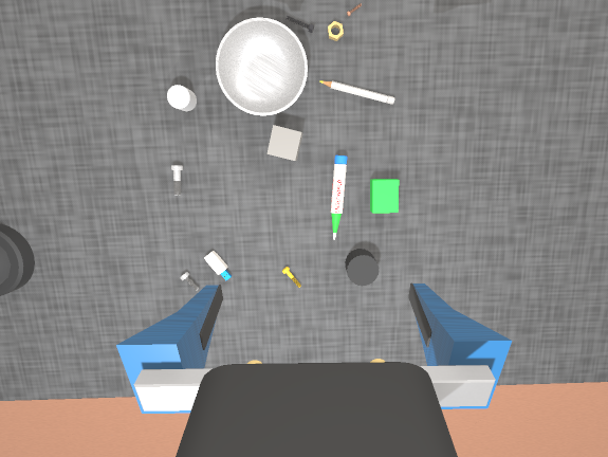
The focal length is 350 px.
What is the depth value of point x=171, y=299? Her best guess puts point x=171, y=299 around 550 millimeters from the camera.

460 millimeters

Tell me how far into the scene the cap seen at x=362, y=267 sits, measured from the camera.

409 millimeters

